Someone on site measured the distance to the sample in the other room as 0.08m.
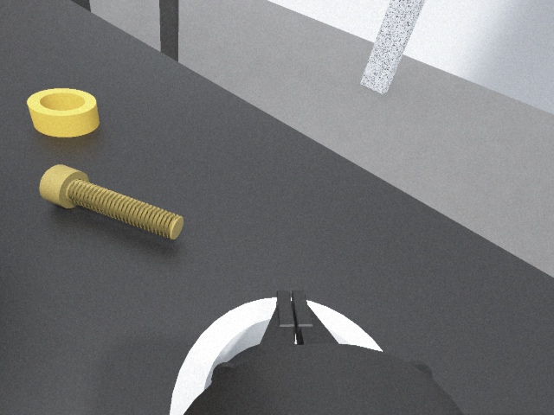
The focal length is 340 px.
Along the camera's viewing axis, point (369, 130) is 2.314m out.
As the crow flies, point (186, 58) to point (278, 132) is 2.651m.
